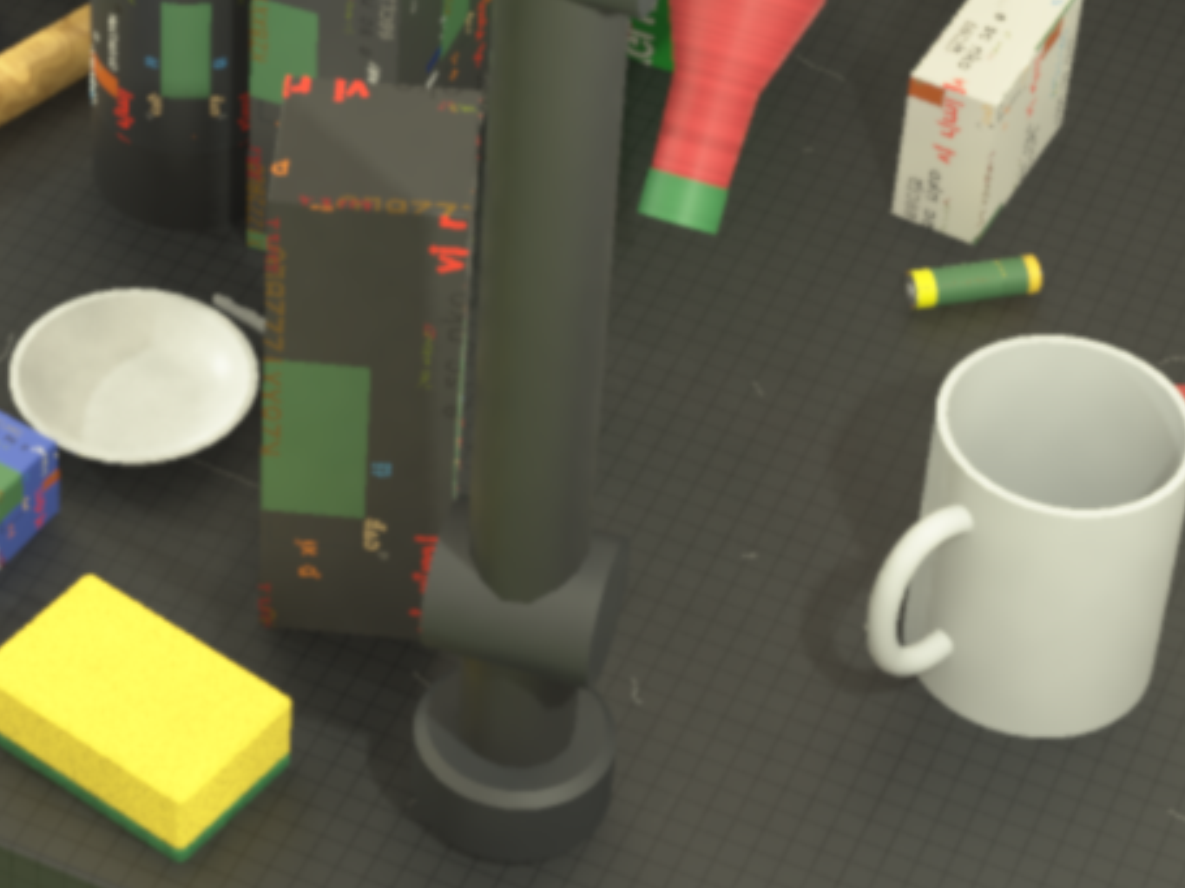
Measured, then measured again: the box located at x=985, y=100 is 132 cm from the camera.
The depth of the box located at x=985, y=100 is 132 cm.
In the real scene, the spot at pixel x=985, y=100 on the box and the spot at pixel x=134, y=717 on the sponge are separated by 33 cm, point to point.
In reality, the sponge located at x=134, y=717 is 5 cm wide.
